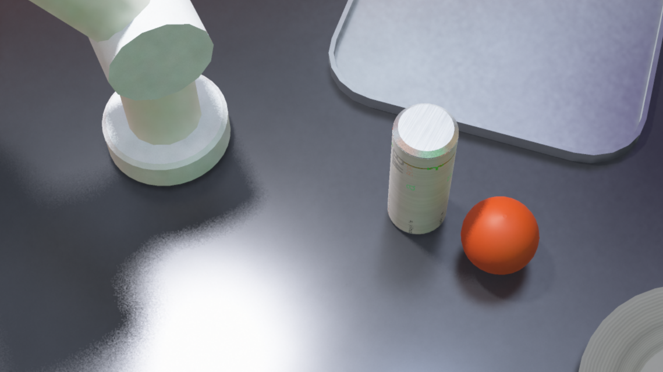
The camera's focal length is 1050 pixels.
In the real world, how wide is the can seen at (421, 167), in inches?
About 2 inches
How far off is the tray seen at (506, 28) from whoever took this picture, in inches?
About 42.2 inches
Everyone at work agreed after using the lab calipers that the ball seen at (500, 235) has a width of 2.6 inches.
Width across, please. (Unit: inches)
2.6 inches
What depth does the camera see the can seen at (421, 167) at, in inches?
About 33.7 inches
